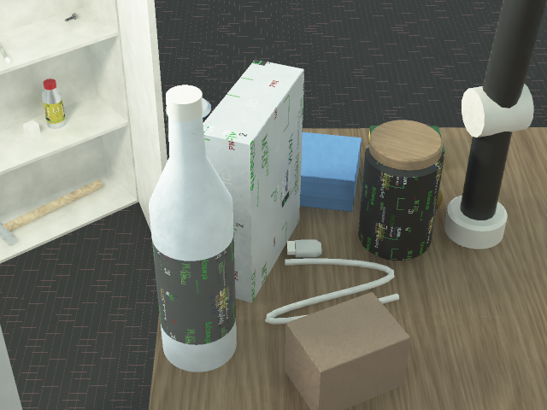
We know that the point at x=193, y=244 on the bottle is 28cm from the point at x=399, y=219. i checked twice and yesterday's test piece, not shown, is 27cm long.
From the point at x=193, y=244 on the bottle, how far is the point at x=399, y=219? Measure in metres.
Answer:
0.28 m
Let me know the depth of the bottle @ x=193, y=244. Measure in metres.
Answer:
about 0.782 m
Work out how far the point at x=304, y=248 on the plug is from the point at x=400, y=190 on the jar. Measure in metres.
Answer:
about 0.135 m
